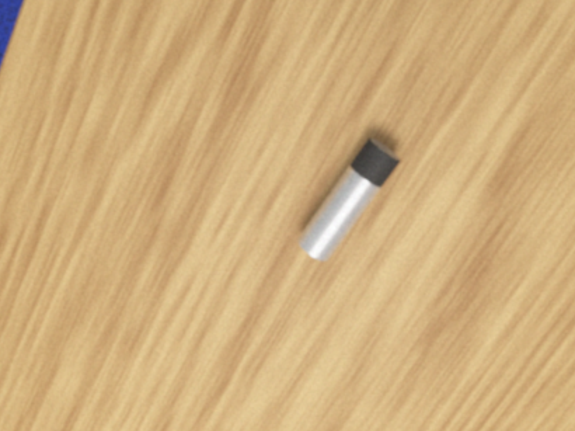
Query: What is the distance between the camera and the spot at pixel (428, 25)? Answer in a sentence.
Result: The z-distance from the camera to the spot at pixel (428, 25) is 34 cm.
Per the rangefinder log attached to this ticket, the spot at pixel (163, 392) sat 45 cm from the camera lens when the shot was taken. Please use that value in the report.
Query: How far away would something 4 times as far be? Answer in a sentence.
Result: That would be 180 cm.
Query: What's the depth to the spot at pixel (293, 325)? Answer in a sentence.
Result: In camera coordinates, the spot at pixel (293, 325) has a depth of 43 cm.
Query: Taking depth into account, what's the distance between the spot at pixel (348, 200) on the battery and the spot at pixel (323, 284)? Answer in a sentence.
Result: Between the spot at pixel (348, 200) on the battery and the spot at pixel (323, 284), the distance is 7 cm.
